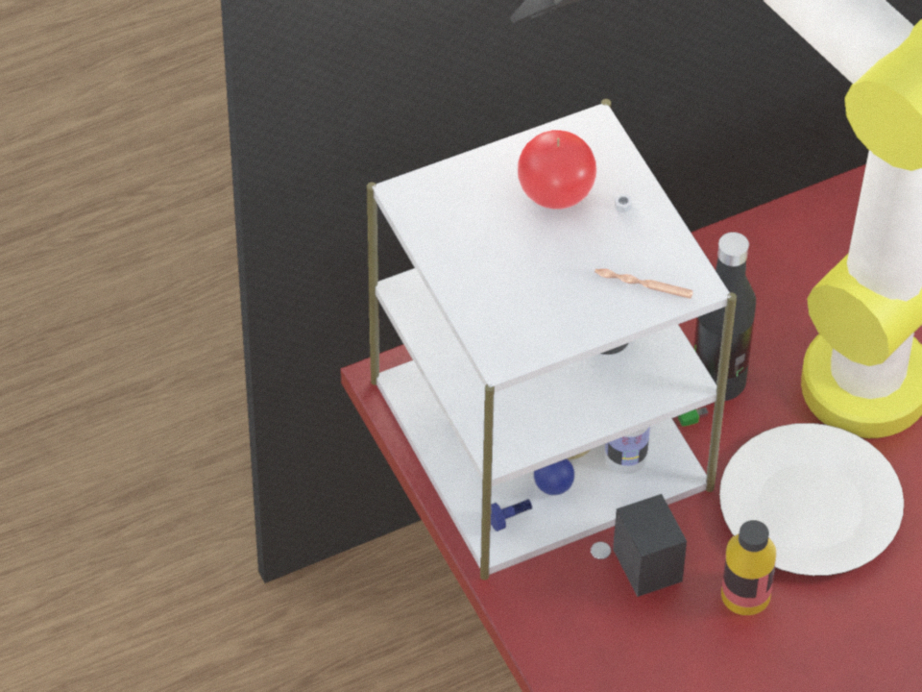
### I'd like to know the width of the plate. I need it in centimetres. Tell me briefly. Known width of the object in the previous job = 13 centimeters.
Width-wise, the plate comes in at 19 centimeters.

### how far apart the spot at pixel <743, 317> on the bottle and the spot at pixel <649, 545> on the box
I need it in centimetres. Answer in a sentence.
The straight-line distance between the spot at pixel <743, 317> on the bottle and the spot at pixel <649, 545> on the box is 27 centimeters.

